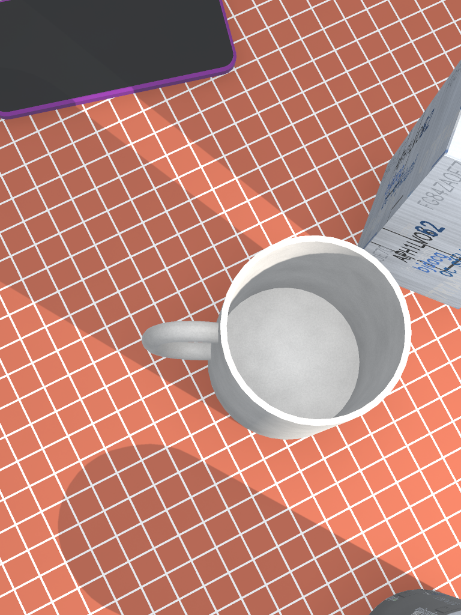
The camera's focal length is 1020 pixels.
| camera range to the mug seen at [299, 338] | 58cm |
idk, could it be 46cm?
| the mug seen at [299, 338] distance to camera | 58cm |
